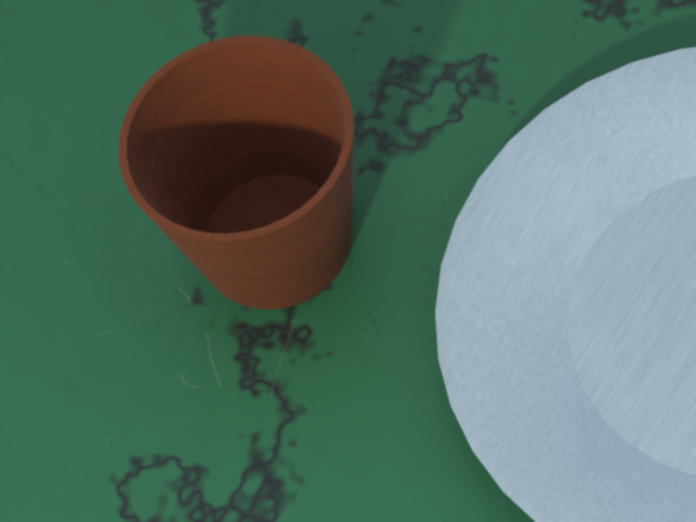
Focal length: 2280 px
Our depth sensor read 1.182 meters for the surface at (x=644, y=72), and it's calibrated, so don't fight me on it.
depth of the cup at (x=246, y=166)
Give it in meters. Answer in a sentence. The distance from the camera to the cup at (x=246, y=166) is 1.202 meters.
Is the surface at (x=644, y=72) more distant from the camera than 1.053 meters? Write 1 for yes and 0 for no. 1
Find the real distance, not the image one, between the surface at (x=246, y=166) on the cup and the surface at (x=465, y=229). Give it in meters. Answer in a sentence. In the real scene, the surface at (x=246, y=166) on the cup and the surface at (x=465, y=229) are separated by 0.127 meters, point to point.
